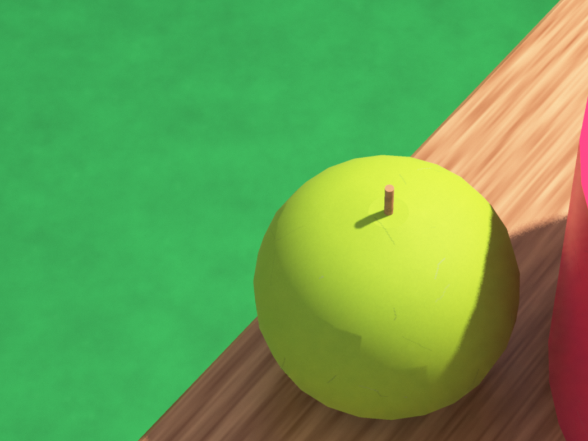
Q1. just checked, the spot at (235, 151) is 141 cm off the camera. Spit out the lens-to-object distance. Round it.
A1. 141 cm.

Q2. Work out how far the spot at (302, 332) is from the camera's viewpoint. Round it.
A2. 37 cm.

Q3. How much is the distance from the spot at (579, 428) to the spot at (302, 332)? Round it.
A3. 8 cm.

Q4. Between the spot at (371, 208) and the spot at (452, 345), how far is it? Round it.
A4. 4 cm.

